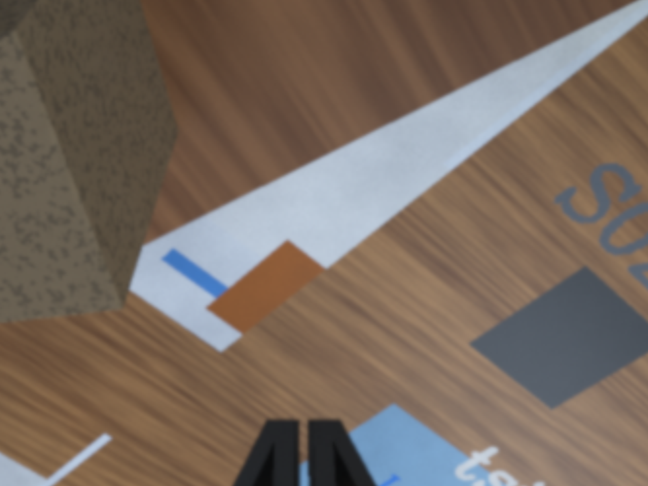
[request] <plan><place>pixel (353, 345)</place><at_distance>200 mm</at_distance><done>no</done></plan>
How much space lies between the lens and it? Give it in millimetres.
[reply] approx. 296 mm
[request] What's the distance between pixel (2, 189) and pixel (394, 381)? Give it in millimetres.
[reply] approx. 176 mm
